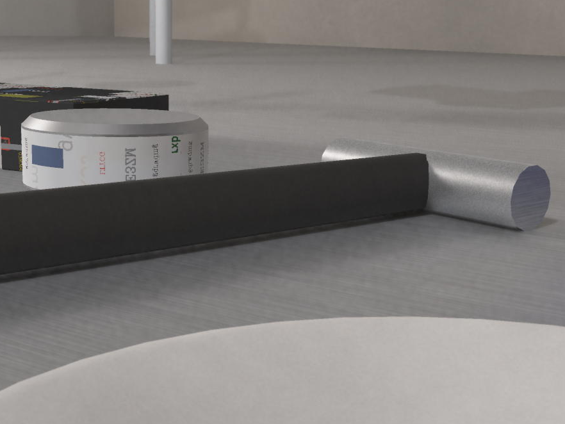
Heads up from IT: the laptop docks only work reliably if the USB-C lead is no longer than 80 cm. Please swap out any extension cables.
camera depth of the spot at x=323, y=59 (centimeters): 215.4
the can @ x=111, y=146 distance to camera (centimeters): 43.7
